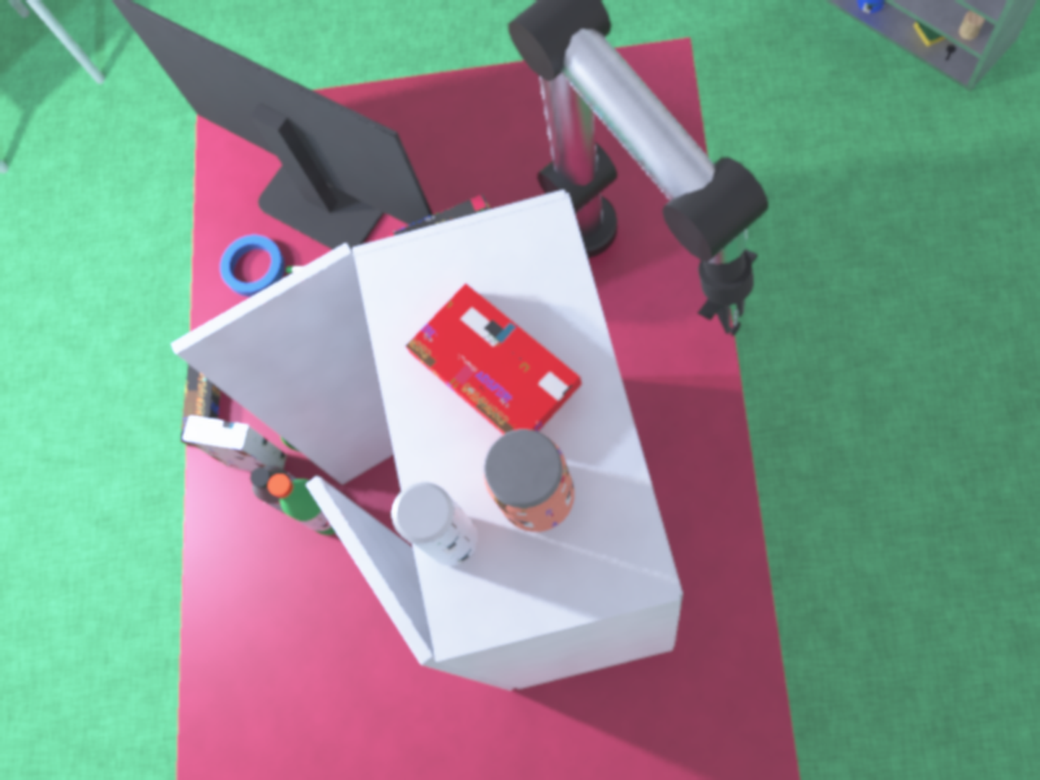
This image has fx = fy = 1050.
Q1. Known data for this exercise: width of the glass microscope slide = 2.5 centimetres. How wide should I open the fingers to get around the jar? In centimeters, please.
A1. around 6.8 centimetres

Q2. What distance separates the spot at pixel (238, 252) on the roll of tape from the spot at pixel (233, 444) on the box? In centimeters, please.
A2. around 43.2 centimetres

